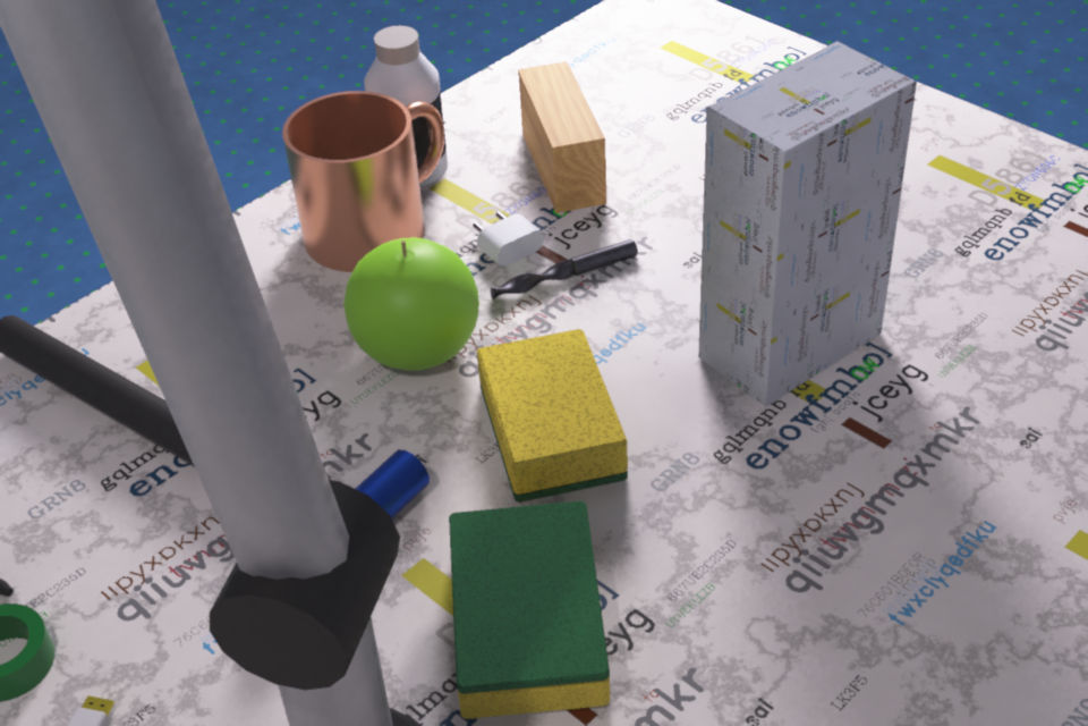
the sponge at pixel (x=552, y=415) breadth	69 mm.
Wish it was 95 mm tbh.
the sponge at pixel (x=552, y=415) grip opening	69 mm.
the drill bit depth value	977 mm.
